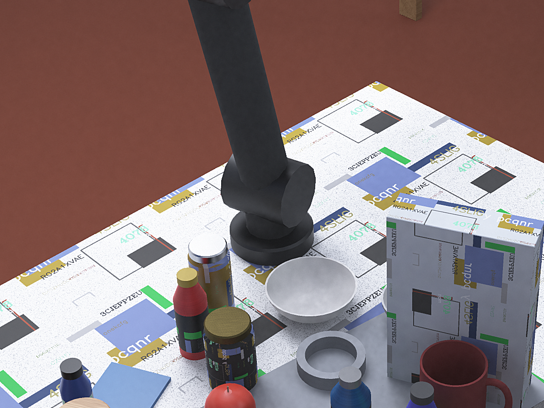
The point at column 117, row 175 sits 394 centimetres from the camera.
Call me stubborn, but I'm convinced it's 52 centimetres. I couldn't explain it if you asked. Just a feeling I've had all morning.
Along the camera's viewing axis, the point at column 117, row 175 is 394 centimetres out.
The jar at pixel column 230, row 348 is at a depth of 175 centimetres.
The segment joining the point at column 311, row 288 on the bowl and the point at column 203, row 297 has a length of 23 centimetres.
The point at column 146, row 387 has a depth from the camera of 183 centimetres.
